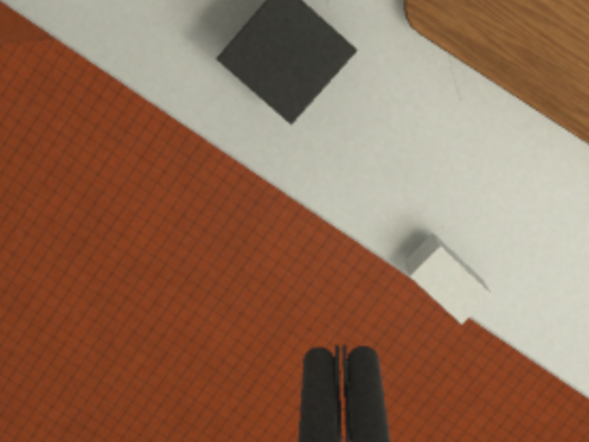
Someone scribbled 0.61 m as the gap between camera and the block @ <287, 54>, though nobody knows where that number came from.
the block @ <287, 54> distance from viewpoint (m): 0.38
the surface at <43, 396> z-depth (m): 1.458
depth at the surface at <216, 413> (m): 1.457
